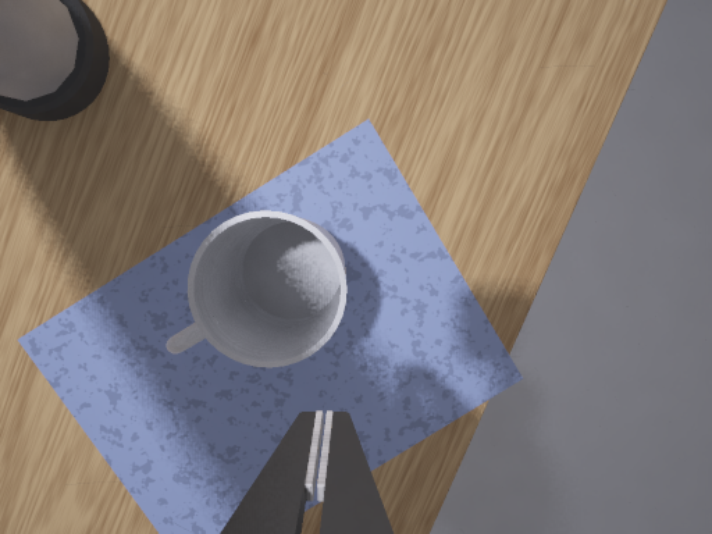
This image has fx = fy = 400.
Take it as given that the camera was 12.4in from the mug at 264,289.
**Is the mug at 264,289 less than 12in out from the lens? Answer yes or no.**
no

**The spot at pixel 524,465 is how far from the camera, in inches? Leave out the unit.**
56

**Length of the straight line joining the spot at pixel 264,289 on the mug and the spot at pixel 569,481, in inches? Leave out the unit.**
62.5

